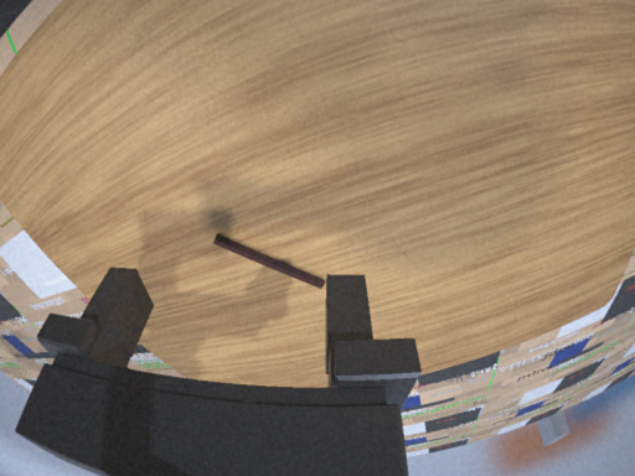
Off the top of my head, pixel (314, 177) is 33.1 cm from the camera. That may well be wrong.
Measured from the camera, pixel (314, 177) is 16.5 cm away.
